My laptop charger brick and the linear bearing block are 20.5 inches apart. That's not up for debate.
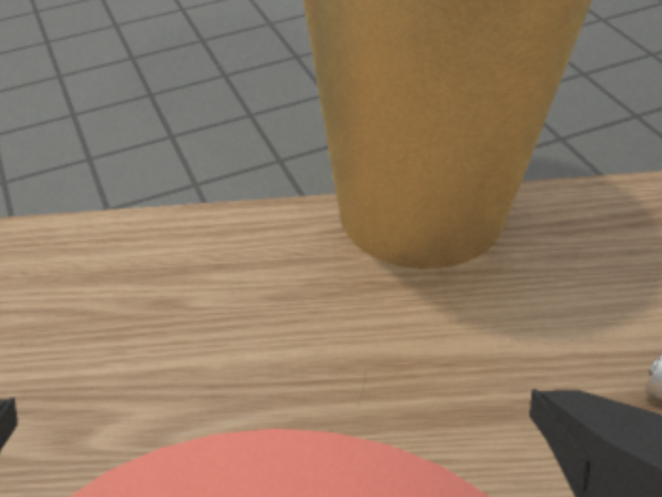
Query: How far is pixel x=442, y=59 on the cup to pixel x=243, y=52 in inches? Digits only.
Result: 7.2
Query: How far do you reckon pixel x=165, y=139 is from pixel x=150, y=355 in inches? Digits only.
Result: 4.4
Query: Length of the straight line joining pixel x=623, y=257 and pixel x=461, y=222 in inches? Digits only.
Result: 2.3
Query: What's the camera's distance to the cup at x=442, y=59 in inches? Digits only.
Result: 7.5
